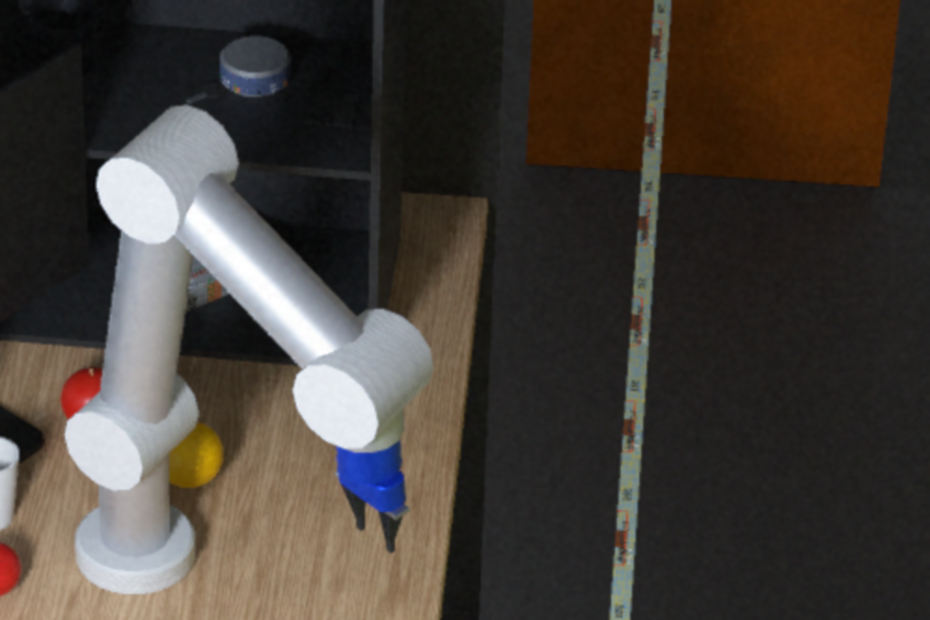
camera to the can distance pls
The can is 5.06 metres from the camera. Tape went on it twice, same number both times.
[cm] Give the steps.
Depth: about 506.0 cm, as given
Answer: 506.0 cm
